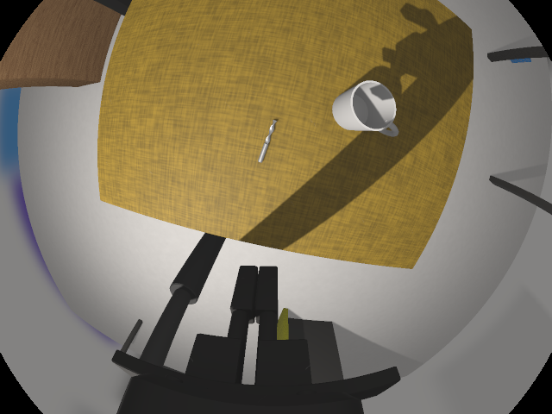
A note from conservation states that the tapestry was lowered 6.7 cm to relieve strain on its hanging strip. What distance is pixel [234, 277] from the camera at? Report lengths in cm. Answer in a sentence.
The distance from the camera to pixel [234, 277] is 143.7 centimetres.

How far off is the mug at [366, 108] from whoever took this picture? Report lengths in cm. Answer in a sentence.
The camera is separated from the mug at [366, 108] by 30.3 centimetres.

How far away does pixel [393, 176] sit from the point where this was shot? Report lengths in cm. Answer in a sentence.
Along the camera's viewing axis, pixel [393, 176] is 35.4 centimetres out.

